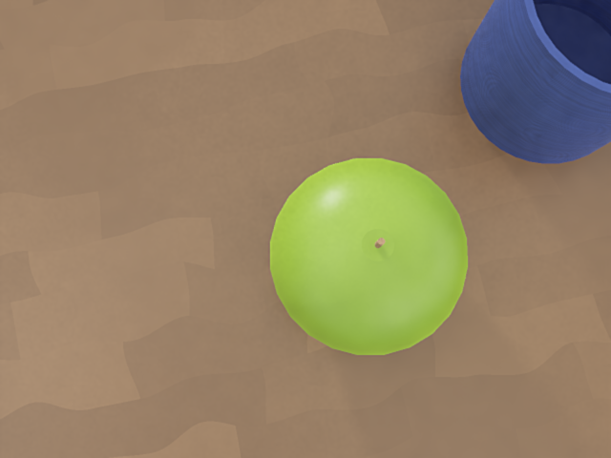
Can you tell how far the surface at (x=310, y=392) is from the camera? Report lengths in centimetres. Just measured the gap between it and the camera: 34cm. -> 34
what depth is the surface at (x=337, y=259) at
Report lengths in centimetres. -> 26.4
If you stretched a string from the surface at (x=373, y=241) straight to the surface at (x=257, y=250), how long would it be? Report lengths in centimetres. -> 10.5
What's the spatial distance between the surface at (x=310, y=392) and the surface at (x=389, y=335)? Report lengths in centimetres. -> 8.7
